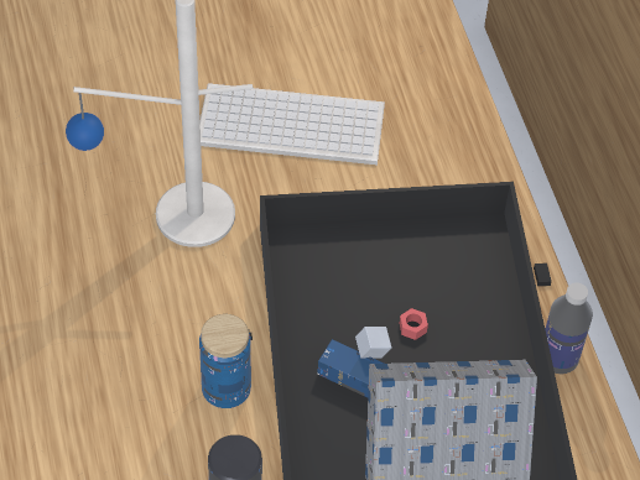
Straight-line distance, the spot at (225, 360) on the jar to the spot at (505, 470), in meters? 0.41 metres
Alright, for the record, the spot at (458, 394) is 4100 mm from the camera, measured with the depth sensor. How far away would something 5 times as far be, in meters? 20.5 metres
